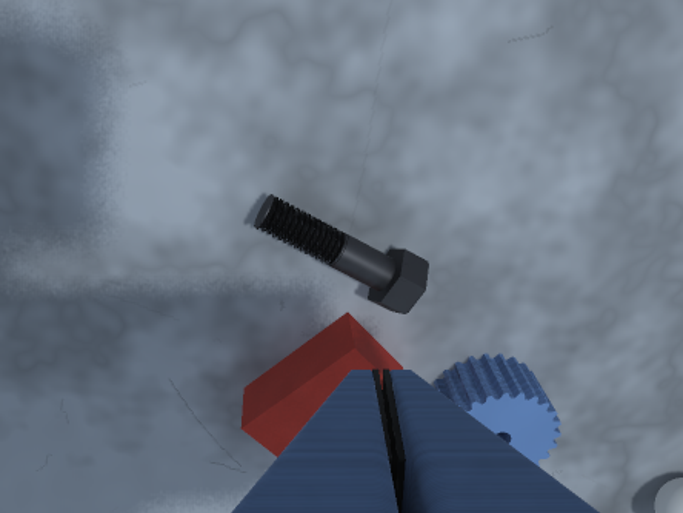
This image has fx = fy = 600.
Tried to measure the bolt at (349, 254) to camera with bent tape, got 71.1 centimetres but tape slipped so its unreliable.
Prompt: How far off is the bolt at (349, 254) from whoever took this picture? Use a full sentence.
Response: The distance from the camera to the bolt at (349, 254) is 15.3 centimetres.

